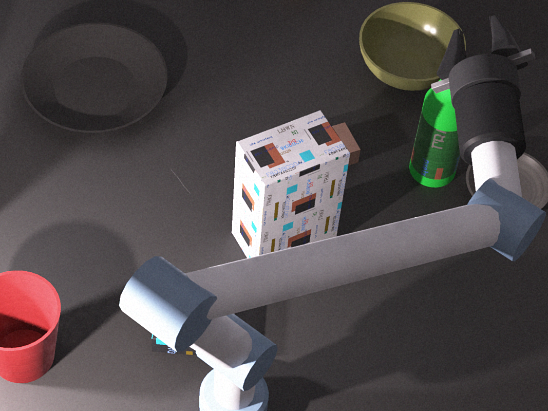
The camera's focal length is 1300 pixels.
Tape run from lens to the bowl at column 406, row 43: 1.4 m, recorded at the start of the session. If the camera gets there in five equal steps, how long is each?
0.28 m.

